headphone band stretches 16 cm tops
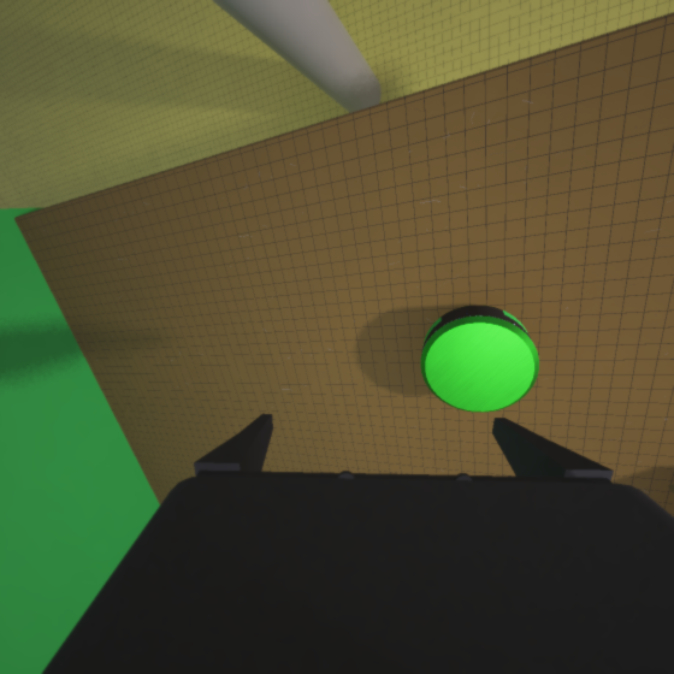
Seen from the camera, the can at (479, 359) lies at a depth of 23.9 cm.
